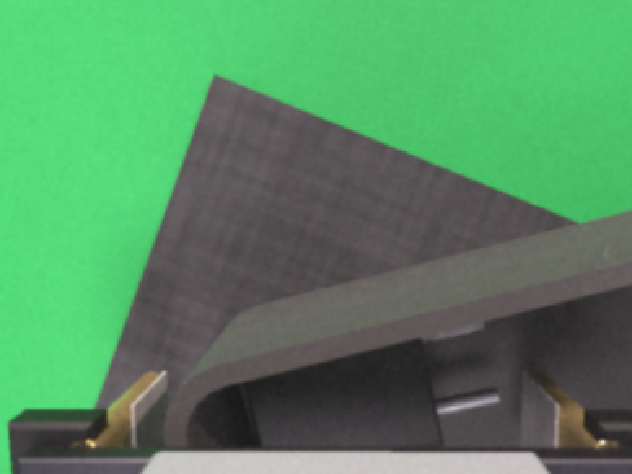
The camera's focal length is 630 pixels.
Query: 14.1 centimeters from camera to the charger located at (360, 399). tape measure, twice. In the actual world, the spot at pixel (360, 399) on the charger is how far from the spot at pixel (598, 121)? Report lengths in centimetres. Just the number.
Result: 9.4
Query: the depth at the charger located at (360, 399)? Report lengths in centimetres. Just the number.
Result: 14.1
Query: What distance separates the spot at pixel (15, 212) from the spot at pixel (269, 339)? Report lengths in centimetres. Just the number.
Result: 8.9
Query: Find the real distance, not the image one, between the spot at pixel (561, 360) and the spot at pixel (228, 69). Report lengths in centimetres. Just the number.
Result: 11.6
